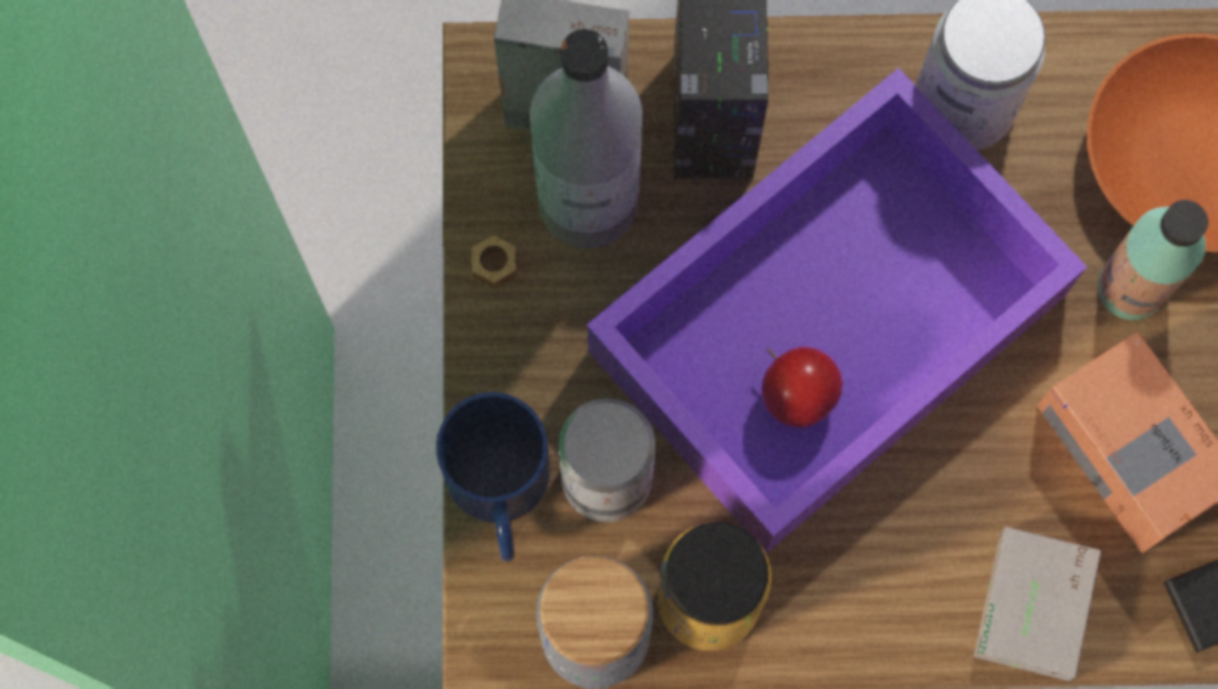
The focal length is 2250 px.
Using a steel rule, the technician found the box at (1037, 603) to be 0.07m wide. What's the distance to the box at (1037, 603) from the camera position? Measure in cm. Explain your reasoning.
Real size = 7.0 cm (given)
Edge pixels: (987, 593), (1088, 614)
Size in pixels = sqrt((1088 - 987)**2 + (614 - 593)**2) = 103 px
Distance from the camera = focal length * real size / size in pixels = 2250 * 7.0 / 103 = 152.9 cm
